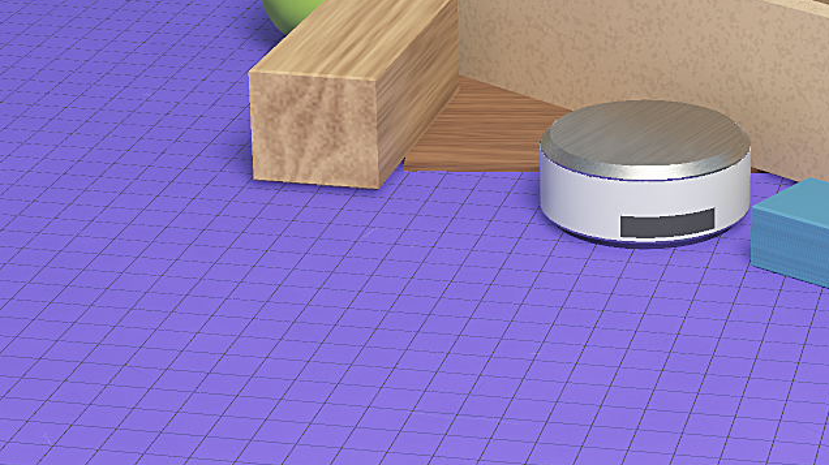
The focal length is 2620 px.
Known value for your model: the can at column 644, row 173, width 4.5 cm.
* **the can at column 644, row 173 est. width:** 4.5 cm
